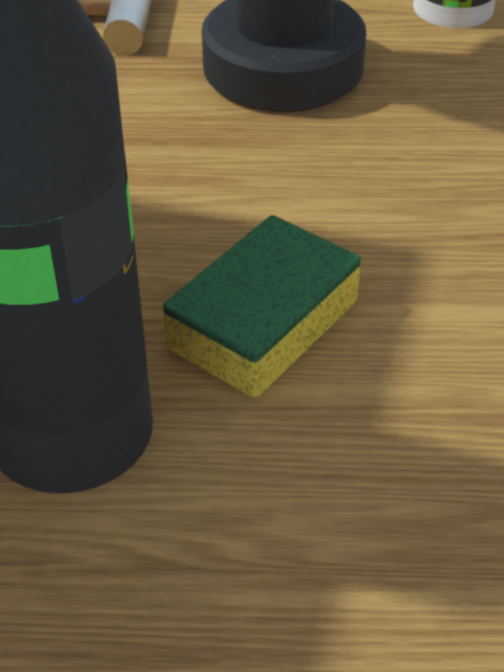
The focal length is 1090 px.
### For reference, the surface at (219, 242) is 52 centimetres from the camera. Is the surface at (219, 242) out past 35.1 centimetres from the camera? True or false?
True.

